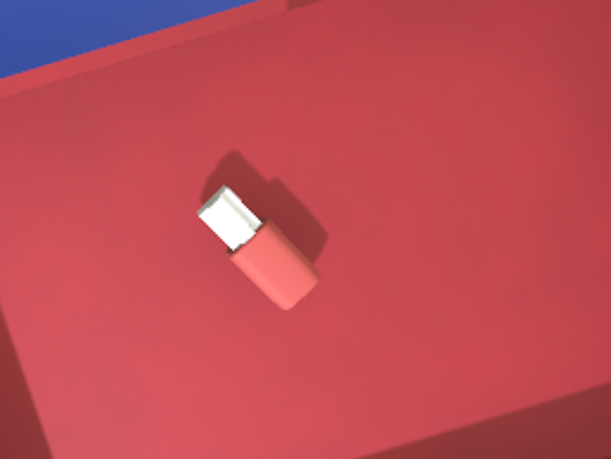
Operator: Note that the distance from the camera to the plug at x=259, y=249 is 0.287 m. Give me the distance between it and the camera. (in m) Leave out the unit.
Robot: 0.287
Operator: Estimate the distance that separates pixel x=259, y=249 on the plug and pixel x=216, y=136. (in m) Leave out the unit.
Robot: 0.044
